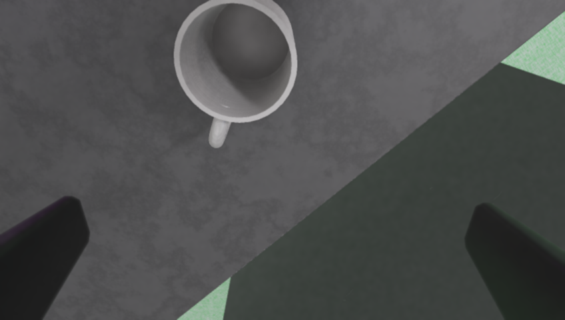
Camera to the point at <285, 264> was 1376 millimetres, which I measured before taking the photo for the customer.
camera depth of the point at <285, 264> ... 1376 millimetres.
